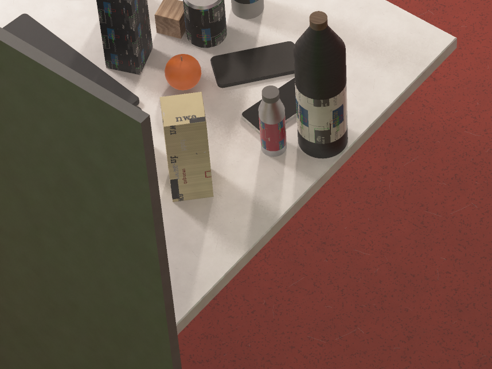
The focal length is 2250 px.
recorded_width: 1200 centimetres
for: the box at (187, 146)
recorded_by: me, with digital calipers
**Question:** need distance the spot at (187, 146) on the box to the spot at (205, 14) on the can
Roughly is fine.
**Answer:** around 35 centimetres

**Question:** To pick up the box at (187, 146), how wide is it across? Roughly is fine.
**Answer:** I think there's been a mix-up: it looks like 7 centimetres, not 1200 centimetres.

